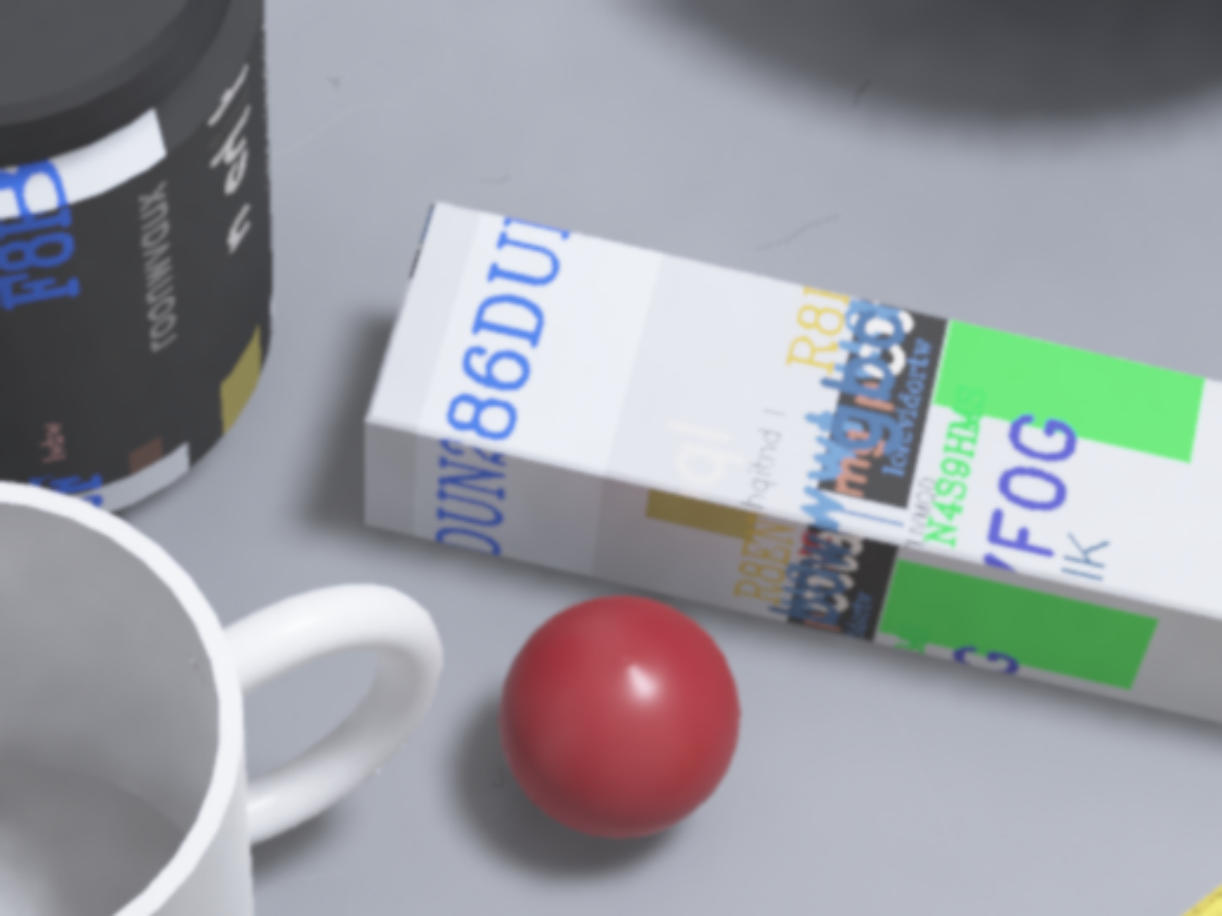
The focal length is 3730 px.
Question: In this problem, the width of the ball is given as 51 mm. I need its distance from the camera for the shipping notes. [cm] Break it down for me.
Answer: True span = 5.1 cm (as stated)
Endpoints: (500, 717), (740, 717)
Apparent span = 740 − 500 = 240 px
Distance = focal length × true span ÷ apparent span = 3730 × 5.1 ÷ 240 = 79.3 cm
